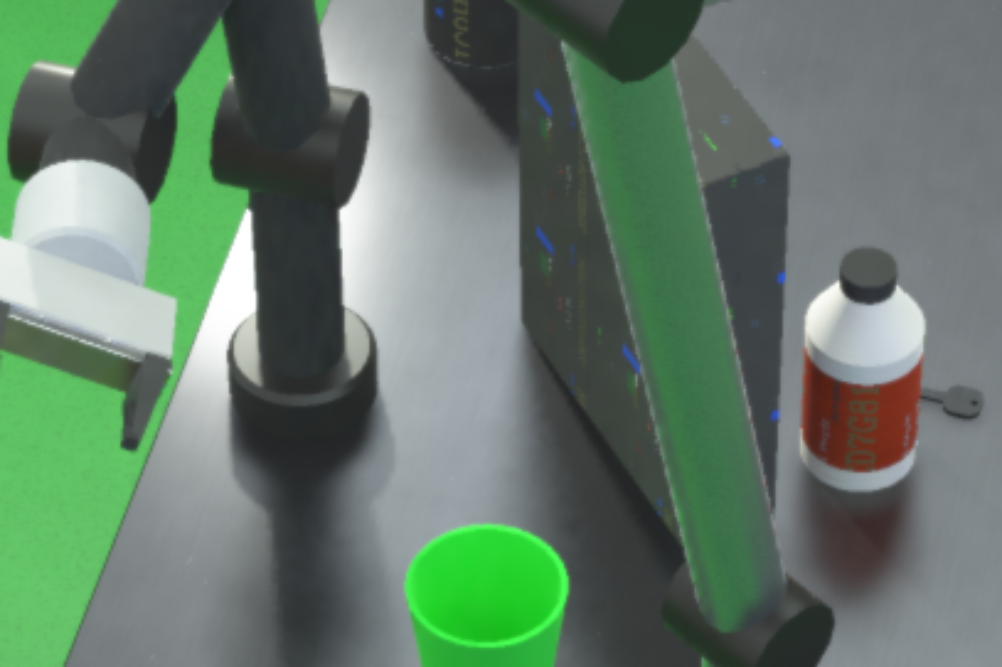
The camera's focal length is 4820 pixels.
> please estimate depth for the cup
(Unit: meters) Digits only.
2.49
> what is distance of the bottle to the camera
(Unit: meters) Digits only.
2.54
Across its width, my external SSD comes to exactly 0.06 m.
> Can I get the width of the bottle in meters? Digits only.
0.06
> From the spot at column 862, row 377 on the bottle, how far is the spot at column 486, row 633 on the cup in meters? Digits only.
0.24
